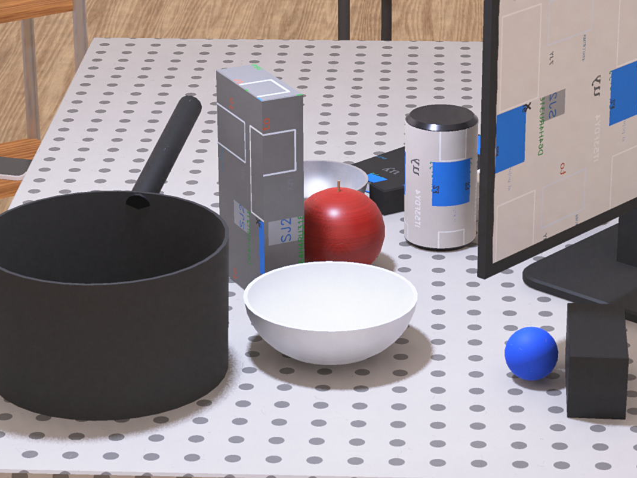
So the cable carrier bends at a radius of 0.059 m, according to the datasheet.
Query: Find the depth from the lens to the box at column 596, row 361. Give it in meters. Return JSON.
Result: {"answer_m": 1.68}
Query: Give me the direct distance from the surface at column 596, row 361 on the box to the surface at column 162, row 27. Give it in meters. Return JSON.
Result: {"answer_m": 4.3}
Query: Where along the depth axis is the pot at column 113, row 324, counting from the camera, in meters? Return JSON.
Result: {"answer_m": 1.67}
